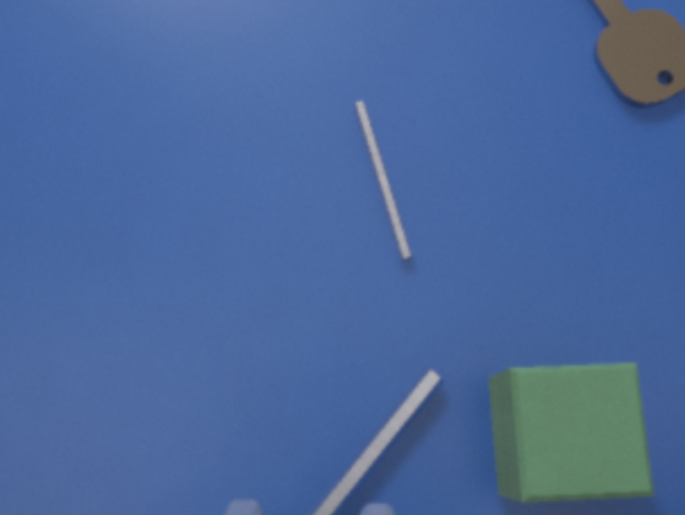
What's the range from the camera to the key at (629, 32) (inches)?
7.6 inches

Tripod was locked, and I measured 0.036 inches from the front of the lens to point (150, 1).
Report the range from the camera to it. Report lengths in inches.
About 7.8 inches, going by the photo. Is 0.036 inches a typo?

